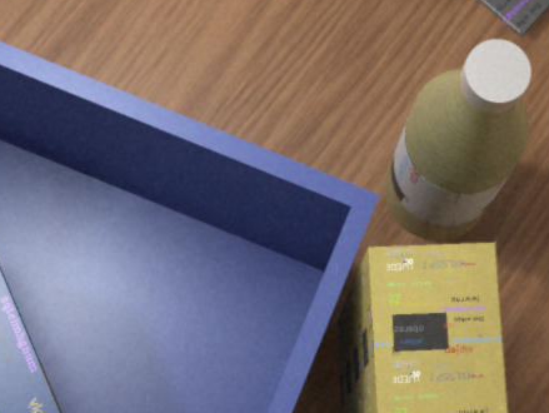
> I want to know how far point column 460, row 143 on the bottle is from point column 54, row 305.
Roughly 268 millimetres.
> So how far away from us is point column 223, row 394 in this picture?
Roughly 1055 millimetres.
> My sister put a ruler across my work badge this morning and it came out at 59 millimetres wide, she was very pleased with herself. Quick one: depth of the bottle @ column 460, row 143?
Roughly 921 millimetres.
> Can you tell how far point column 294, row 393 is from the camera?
Roughly 888 millimetres.
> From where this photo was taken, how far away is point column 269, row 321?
Roughly 1065 millimetres.
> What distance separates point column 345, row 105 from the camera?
Roughly 1097 millimetres.
